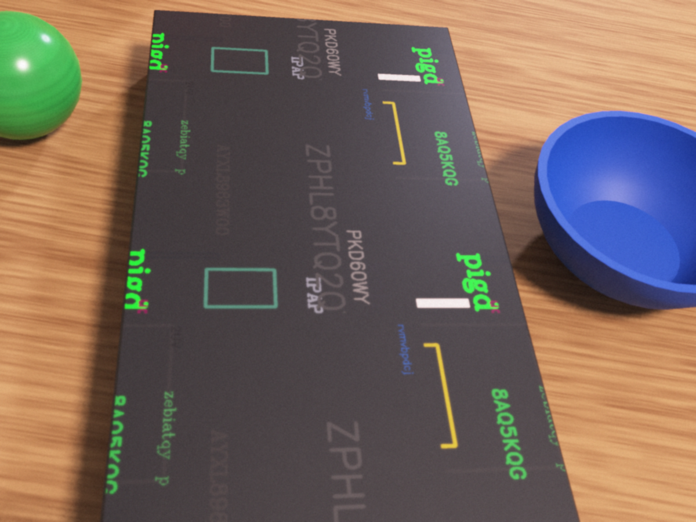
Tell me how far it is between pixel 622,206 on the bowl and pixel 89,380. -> 7.8 in
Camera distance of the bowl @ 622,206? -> 11.4 in
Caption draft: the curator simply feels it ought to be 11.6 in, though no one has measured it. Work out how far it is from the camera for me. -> 11.4 in
